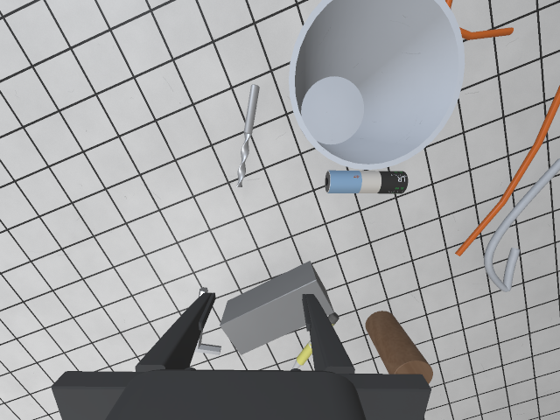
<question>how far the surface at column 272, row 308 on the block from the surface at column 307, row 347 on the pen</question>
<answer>~92 mm</answer>
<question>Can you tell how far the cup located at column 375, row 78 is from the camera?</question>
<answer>~168 mm</answer>
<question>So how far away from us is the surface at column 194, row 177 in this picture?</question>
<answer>~213 mm</answer>
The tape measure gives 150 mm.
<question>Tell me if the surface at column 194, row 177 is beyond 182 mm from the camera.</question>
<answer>no</answer>
